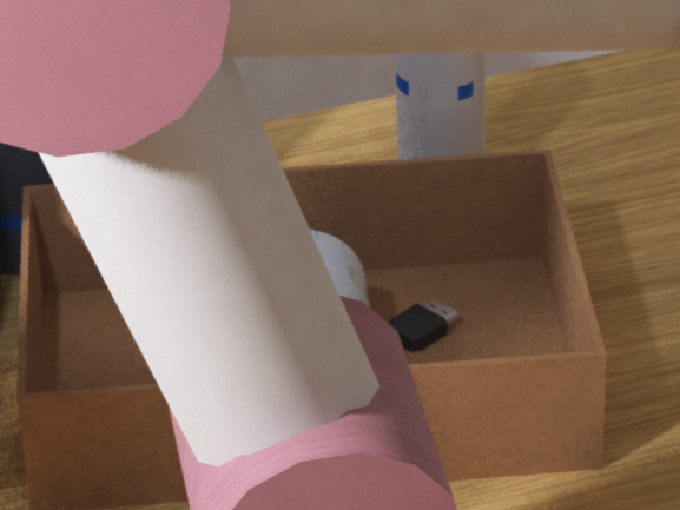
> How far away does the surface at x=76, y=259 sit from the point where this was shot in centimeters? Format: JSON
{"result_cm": 155}
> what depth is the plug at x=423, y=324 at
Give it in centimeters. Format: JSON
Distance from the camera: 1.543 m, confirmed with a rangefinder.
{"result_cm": 154.3}
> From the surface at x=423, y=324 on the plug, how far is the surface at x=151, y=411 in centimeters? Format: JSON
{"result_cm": 20.5}
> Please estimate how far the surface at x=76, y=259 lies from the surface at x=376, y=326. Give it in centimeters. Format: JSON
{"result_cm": 43.9}
